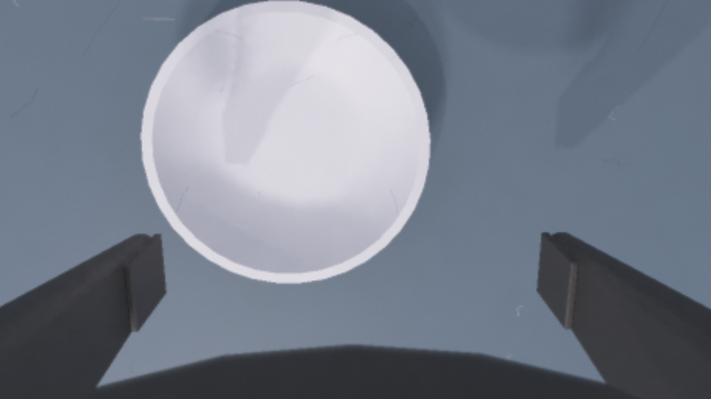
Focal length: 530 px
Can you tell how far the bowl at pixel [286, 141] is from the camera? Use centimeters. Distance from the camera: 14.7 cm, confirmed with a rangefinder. 14.7 centimeters
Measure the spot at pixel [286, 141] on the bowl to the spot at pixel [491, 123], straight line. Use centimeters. 5.9 centimeters
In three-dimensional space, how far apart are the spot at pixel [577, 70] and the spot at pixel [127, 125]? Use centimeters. 12.7 centimeters
